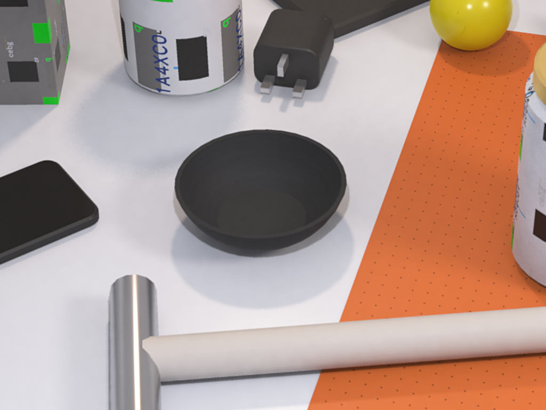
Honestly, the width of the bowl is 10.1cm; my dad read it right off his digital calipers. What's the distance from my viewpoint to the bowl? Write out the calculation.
True size ≈ 10.1 cm, as given
Edge pixels: (175, 190), (345, 190)
Size in pixels = 345 - 175 = 170 px
Focal length ≈ 1620 px
Distance from the camera = focal length × true size / size in pixels = 1620 × 10.1 / 170 = 96.2 cm
